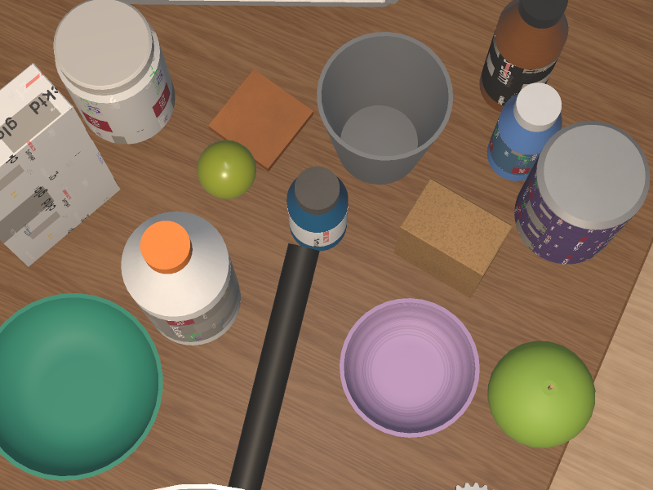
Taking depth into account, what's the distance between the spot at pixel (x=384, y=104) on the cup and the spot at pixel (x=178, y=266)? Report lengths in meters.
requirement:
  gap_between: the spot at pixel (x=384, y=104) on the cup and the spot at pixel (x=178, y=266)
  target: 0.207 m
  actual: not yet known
It comes to 0.258 m.
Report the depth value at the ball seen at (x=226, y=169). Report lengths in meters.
The camera is 0.893 m from the ball seen at (x=226, y=169).
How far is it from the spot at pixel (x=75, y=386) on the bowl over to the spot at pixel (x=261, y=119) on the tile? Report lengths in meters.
That's roughly 0.237 m.
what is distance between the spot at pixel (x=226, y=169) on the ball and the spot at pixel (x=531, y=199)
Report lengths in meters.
About 0.214 m, straight-line.
